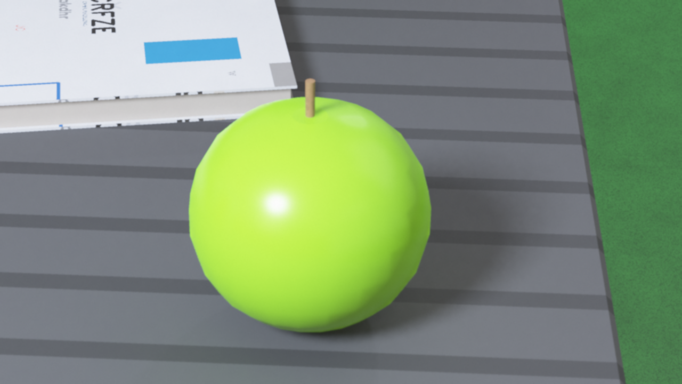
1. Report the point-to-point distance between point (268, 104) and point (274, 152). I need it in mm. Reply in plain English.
27 mm or so.
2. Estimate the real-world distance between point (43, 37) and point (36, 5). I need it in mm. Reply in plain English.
My estimate is 27 mm.
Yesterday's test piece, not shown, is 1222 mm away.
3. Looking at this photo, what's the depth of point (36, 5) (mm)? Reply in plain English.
I'd estimate 583 mm.
